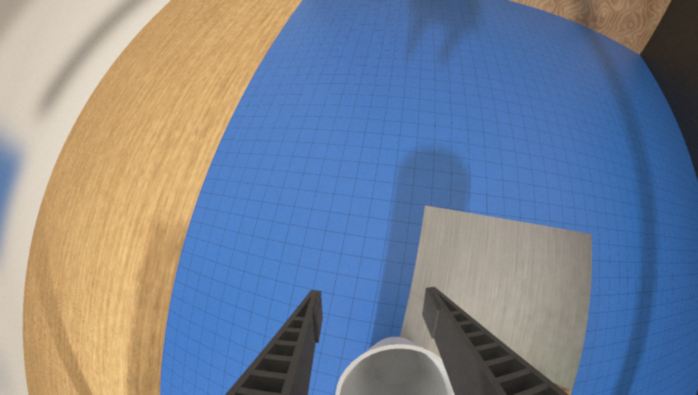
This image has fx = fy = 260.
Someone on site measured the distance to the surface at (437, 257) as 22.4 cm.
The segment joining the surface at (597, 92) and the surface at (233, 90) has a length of 133.8 cm.
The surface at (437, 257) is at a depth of 22.4 cm.
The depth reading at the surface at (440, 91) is 29.3 cm.
